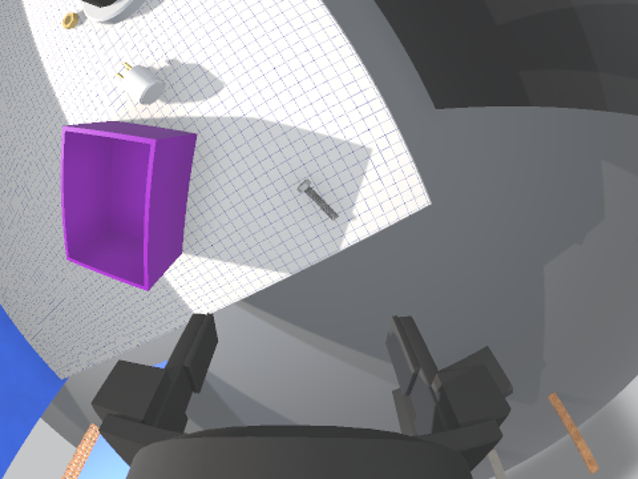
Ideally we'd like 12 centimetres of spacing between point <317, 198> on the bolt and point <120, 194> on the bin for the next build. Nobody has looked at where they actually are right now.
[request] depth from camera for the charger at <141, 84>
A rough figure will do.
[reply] 19 centimetres.
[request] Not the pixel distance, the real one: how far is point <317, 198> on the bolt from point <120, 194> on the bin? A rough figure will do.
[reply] 22 centimetres.
